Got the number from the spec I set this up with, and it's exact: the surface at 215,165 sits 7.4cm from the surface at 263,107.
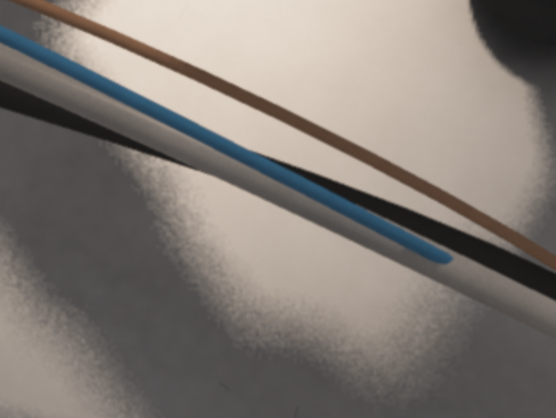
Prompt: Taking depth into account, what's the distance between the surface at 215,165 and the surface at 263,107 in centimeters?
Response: 7.4cm

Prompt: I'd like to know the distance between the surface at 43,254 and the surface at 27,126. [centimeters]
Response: about 5cm

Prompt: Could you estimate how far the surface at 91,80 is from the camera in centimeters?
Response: about 49.7cm

